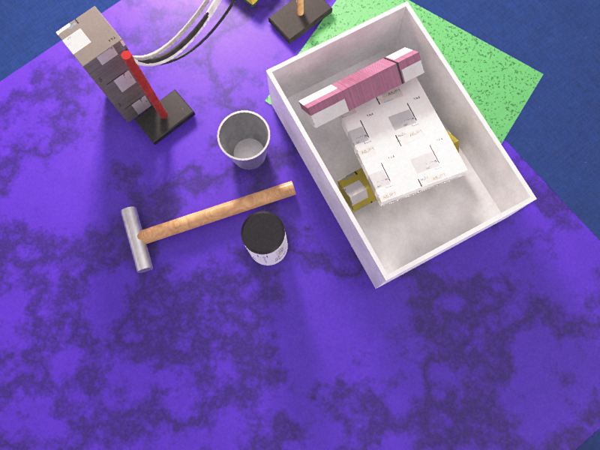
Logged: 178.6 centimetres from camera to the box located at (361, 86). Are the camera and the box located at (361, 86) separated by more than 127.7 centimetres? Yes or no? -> Yes
